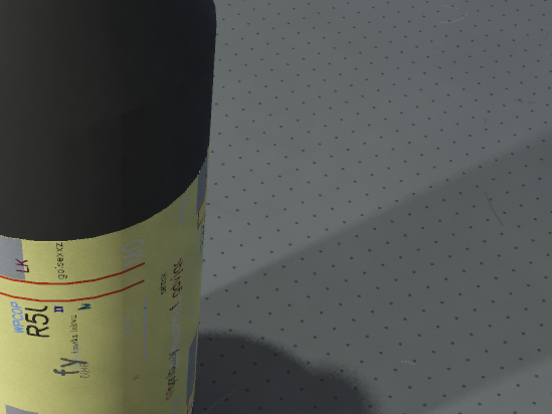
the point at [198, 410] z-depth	0.428 meters
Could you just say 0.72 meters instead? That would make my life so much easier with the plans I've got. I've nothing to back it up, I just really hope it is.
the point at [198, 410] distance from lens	0.428 meters
